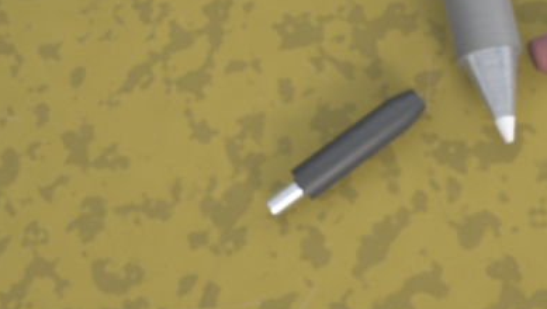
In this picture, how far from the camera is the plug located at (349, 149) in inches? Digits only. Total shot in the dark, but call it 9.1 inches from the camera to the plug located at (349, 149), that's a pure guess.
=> 8.7
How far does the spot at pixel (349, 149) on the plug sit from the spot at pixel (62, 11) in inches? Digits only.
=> 4.1
